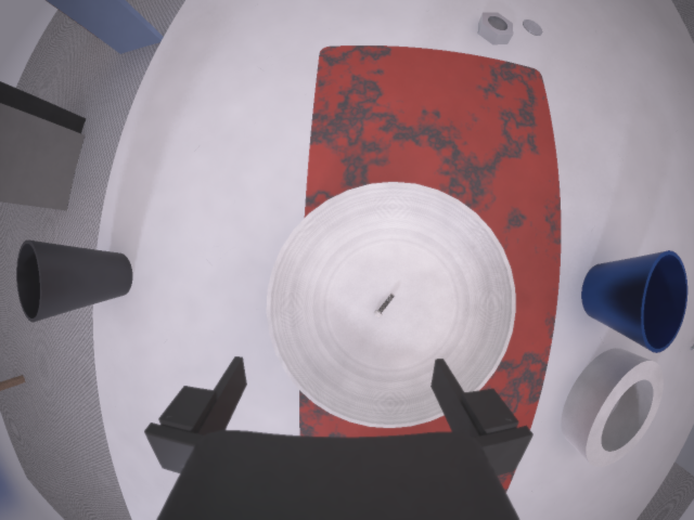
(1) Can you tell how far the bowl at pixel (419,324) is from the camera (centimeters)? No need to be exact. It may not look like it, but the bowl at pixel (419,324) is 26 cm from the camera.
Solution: 26 cm
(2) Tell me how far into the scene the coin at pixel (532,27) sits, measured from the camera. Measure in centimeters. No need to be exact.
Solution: 24 cm
